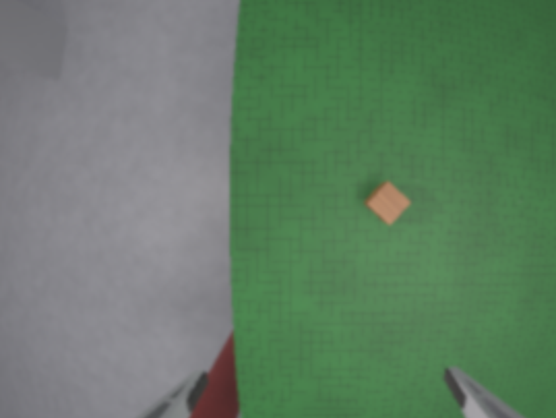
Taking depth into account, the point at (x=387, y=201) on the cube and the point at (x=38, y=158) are 1.66 meters apart.
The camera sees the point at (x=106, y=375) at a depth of 1.42 meters.
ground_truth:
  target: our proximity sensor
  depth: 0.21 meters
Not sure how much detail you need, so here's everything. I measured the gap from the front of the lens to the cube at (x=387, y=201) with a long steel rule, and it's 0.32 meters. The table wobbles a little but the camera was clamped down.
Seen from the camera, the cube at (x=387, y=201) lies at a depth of 0.32 meters.
